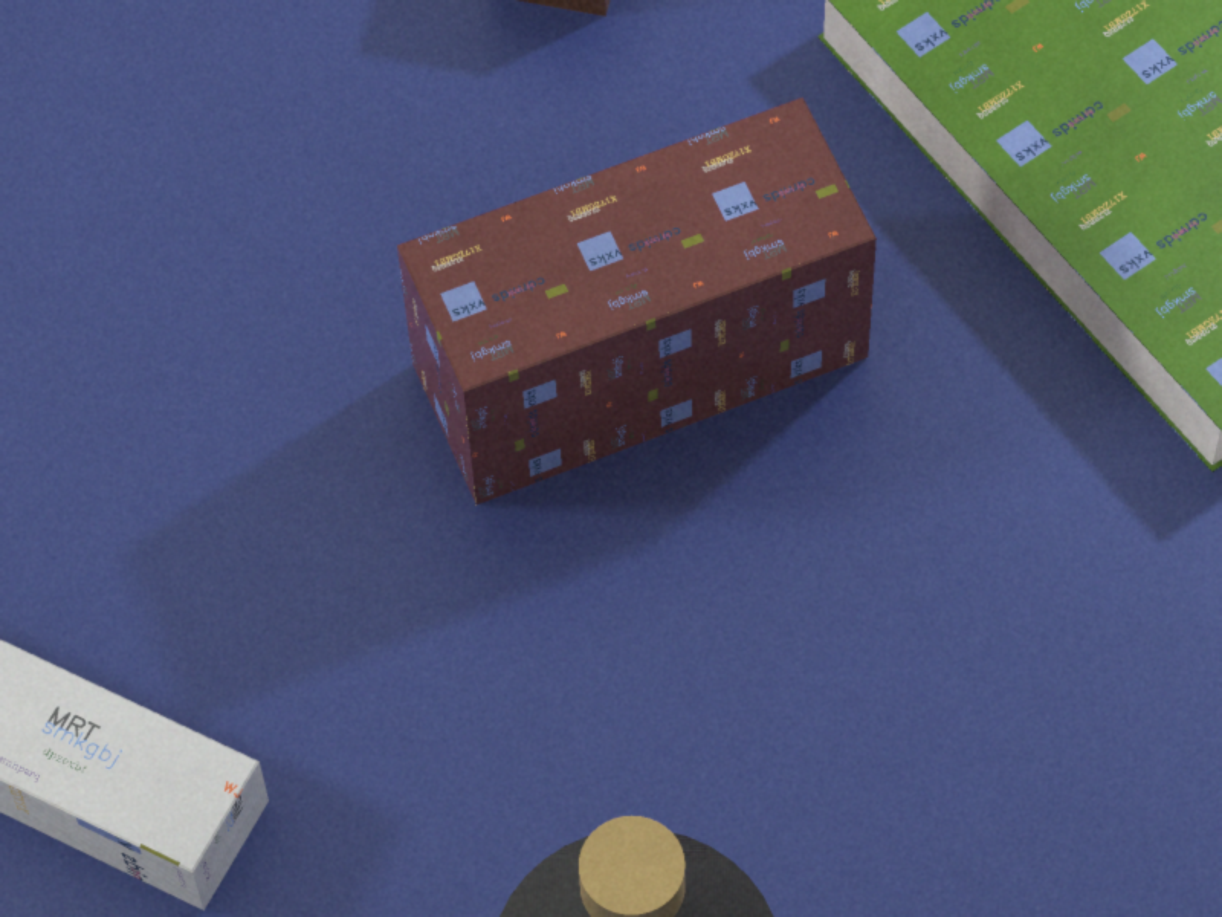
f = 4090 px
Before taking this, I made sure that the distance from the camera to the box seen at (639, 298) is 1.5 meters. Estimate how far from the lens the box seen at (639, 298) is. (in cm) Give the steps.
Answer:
Depth ~ 150.0 cm, as given
No estimate is needed, so the answer is 150.0 cm.
